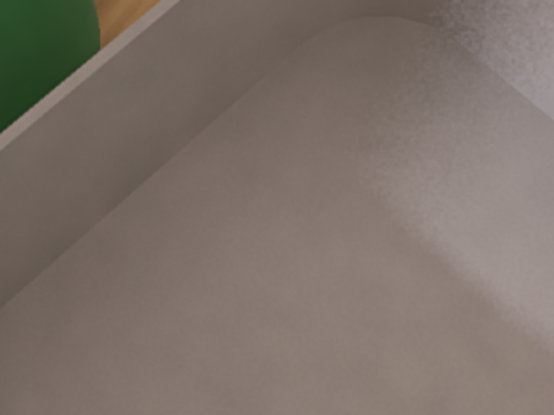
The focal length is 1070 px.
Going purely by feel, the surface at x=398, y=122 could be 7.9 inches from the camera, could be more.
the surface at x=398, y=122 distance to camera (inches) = 9.3
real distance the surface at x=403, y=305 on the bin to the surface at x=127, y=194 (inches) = 2.5
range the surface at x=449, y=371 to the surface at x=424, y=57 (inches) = 2.8
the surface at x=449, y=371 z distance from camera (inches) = 8.5
